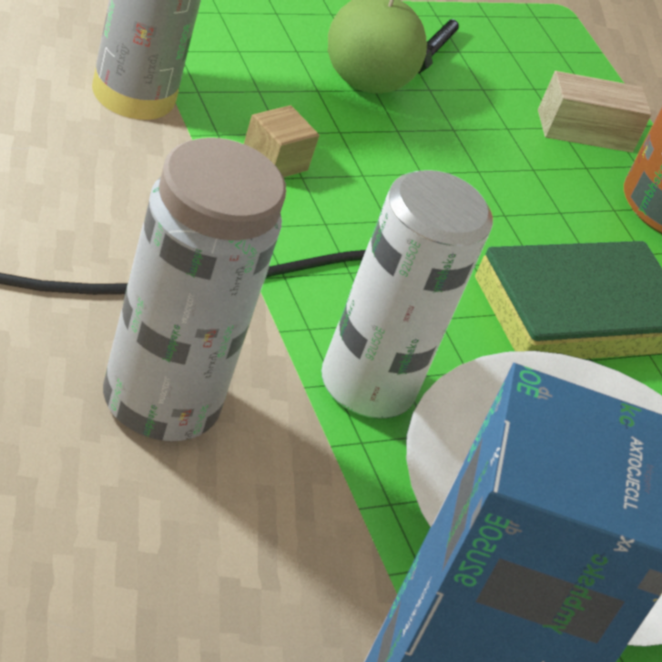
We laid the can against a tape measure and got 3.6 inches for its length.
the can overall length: 3.6 inches
